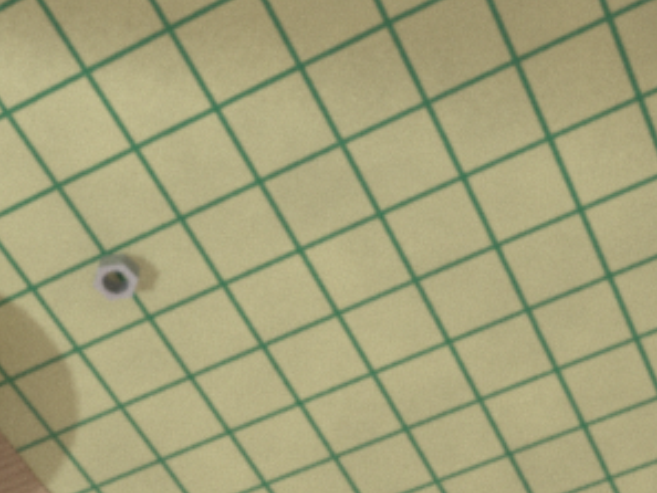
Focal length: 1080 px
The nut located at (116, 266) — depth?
41.9 centimetres.

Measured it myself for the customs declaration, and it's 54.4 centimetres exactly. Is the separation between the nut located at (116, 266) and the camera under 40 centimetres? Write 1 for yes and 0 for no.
0

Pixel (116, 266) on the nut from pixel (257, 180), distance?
8.5 centimetres.

